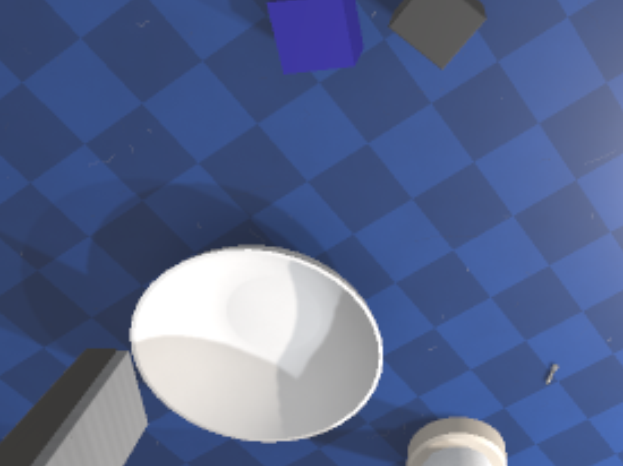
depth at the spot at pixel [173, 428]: 62.4 centimetres.
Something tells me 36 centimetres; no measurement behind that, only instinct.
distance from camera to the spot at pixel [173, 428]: 62.4 centimetres.
